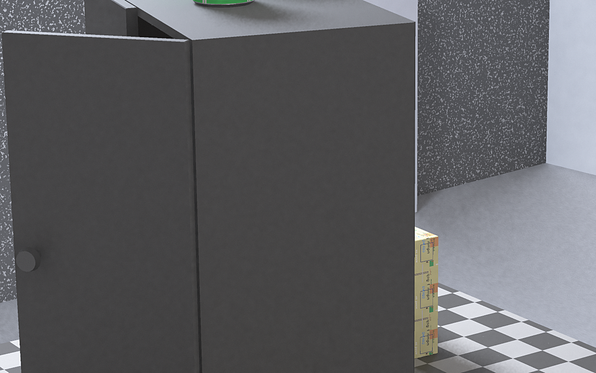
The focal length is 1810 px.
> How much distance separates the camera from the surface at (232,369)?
2.02 m from the camera.
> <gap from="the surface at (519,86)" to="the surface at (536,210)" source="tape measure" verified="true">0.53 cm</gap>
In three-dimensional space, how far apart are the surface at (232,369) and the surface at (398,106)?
The distance is about 0.35 m.
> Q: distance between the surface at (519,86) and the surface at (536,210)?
0.53 cm can't be right. It looks like about 0.53 m.
